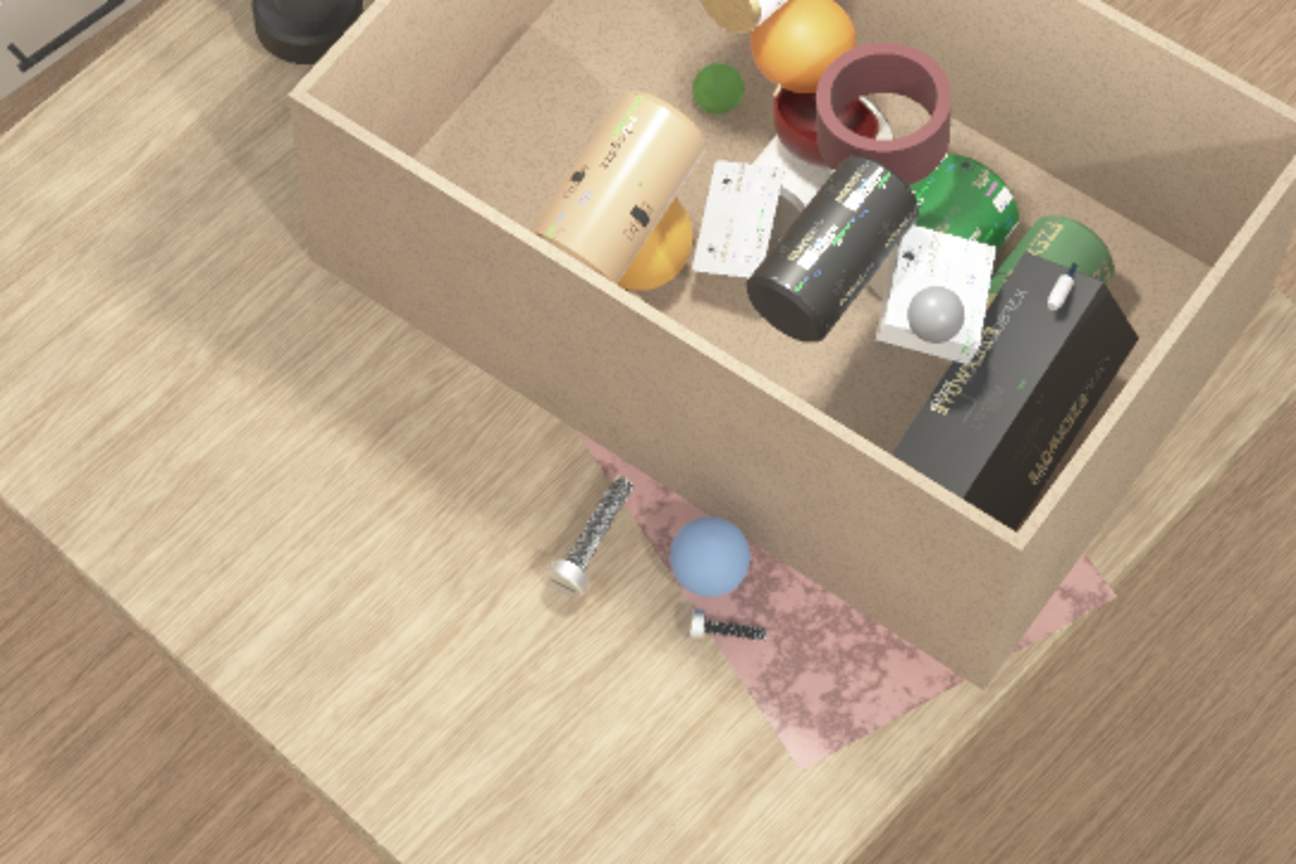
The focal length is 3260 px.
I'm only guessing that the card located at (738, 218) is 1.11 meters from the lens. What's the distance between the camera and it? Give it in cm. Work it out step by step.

Real span: about 5.1 cm
Endpoints: (704, 212), (770, 226)
Span in the image = sqrt((770 - 704)^2 + (226 - 212)^2) = 67 px
Distance from the camera = focal length * real span / span in the image = 3260 * 5.1 / 67 = 248.1 cm
